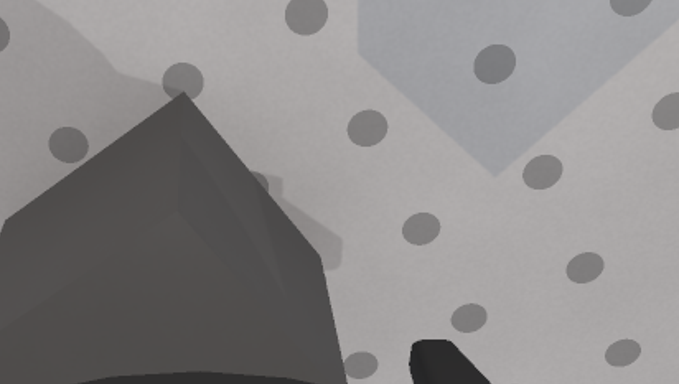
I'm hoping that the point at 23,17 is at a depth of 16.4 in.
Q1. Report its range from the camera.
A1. Maybe 4.9 in.

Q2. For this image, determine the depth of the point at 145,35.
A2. Looks like 5.1 in.

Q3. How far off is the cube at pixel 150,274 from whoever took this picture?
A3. Its depth is about 4.1 in.

